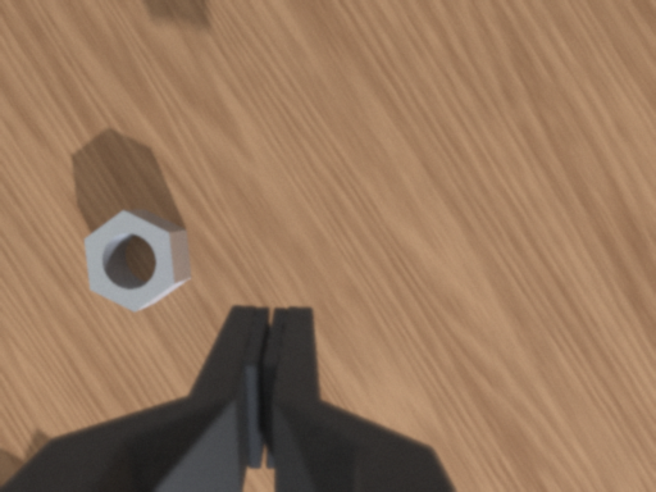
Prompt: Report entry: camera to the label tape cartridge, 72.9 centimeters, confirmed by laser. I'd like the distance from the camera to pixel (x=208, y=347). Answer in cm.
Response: Roughly 16.2 centimeters

